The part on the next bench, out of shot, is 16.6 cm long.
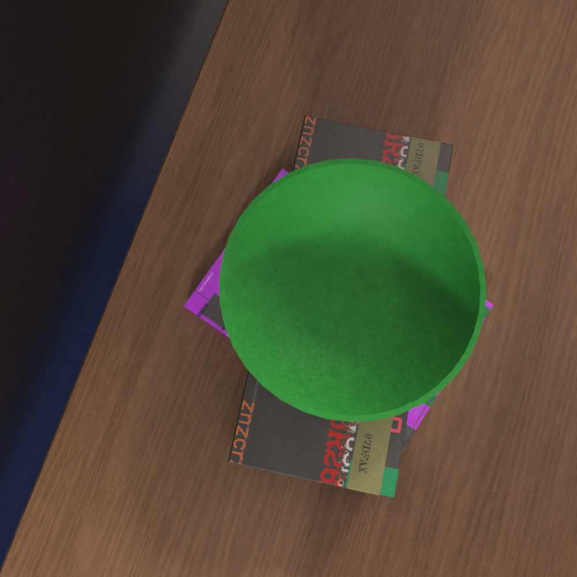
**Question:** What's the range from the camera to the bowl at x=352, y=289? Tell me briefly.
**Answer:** The bowl at x=352, y=289 has a depth from the camera of 30.6 cm.

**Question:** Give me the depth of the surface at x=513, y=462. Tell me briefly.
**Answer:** In camera coordinates, the surface at x=513, y=462 has a depth of 35.1 cm.

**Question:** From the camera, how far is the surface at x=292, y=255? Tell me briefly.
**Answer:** In camera coordinates, the surface at x=292, y=255 has a depth of 30.8 cm.

